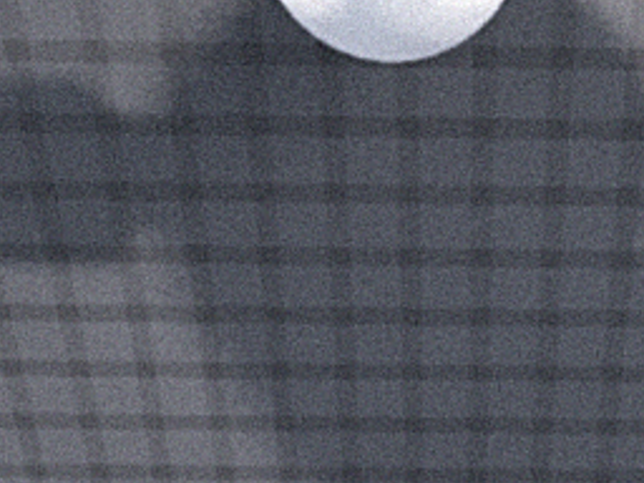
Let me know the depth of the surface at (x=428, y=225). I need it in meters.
about 0.214 m
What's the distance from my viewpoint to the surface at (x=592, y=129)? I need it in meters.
about 0.199 m
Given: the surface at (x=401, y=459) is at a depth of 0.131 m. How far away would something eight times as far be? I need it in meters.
1.048 m
